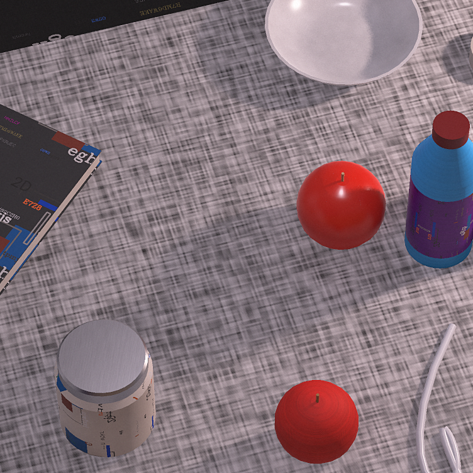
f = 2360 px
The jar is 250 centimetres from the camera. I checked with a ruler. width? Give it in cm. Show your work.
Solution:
Depth = 250.0 cm (as stated)
Edges: (57, 393), (154, 382)
Apparent span = √((154 − 57)² + (393 − 382)²) = 98 px
Real span = depth × apparent span ÷ focal length = 250.0 × 98 ÷ 2360 = 10.4 cm
